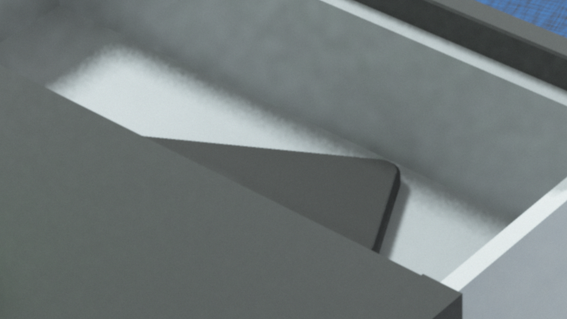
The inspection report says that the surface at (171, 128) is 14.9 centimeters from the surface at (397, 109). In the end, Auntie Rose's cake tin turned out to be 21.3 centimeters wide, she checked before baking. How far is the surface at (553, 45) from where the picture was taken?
128.6 centimeters
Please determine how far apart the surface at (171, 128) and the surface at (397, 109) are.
14.9 centimeters
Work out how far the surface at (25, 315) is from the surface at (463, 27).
34.8 centimeters
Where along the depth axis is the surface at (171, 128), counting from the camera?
144.1 centimeters
